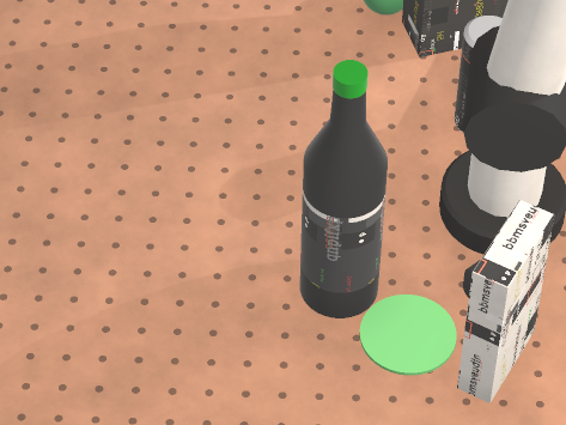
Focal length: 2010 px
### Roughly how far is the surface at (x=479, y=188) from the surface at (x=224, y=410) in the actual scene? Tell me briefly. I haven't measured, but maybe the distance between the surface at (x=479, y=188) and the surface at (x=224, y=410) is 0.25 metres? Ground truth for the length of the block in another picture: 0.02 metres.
The distance from the surface at (x=479, y=188) to the surface at (x=224, y=410) is 0.33 metres.

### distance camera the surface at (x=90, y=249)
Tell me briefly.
The camera is separated from the surface at (x=90, y=249) by 1.98 metres.

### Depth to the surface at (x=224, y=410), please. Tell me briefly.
The camera sees the surface at (x=224, y=410) at a depth of 1.86 metres.

